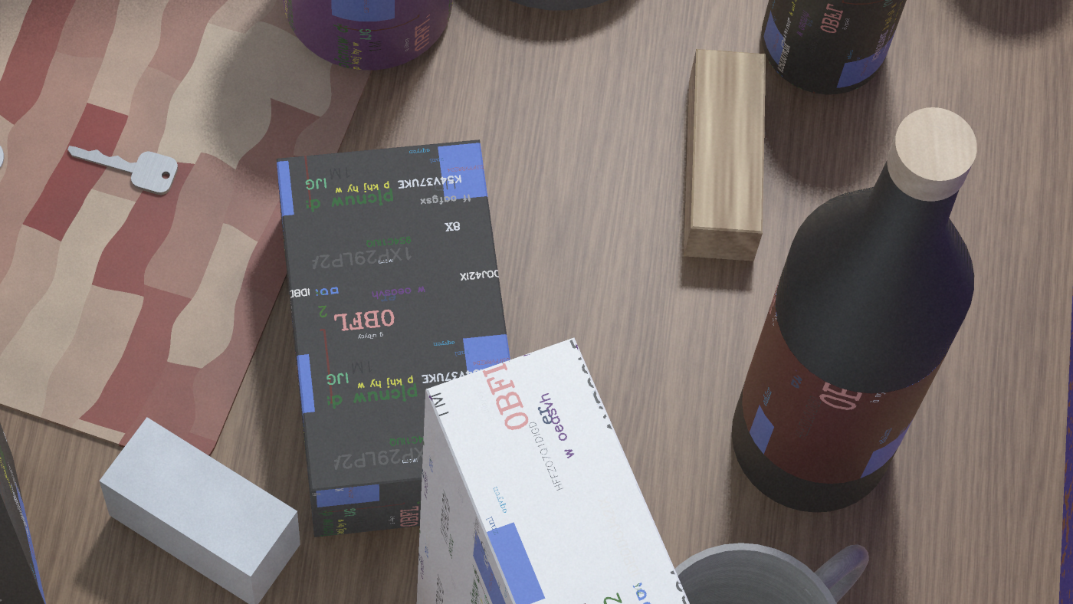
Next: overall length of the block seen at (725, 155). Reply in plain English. The true length of the block seen at (725, 155), not its pixel size, is 102mm.
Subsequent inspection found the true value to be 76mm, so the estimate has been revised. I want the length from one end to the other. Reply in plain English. The span of the block seen at (725, 155) along its longest direction is 76mm.
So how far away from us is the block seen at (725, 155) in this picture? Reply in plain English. The block seen at (725, 155) sits 937mm from the camera.
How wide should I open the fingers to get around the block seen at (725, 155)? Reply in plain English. Width-wise, the block seen at (725, 155) comes in at 27mm.
